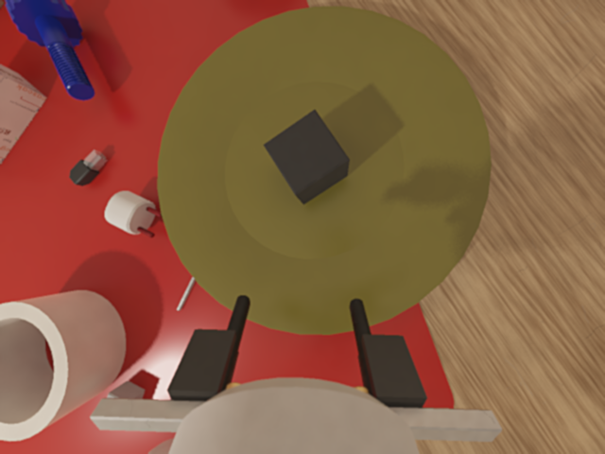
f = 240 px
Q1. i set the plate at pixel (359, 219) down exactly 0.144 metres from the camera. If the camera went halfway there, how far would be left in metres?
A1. 0.072

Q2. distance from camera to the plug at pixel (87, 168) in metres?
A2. 0.168

